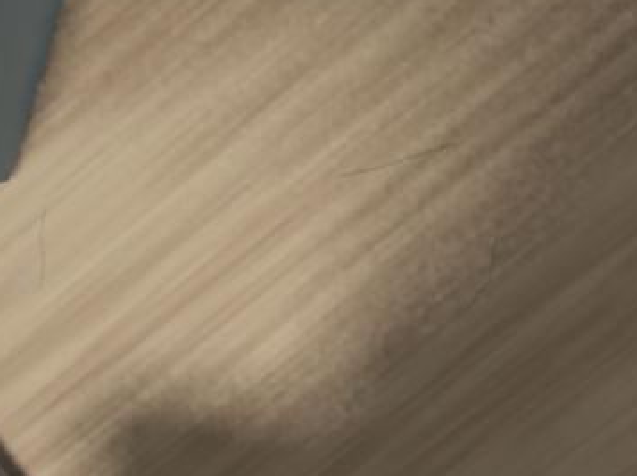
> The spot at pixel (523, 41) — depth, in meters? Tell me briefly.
Approximately 0.142 meters.
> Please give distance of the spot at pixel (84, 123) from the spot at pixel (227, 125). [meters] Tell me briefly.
They're about 0.024 meters apart.
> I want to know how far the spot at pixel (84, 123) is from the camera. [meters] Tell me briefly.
I'd say 0.151 meters.
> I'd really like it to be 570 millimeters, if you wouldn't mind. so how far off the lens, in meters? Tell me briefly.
0.151 meters or so.
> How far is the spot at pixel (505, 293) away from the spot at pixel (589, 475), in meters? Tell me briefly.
Close to 0.037 meters.
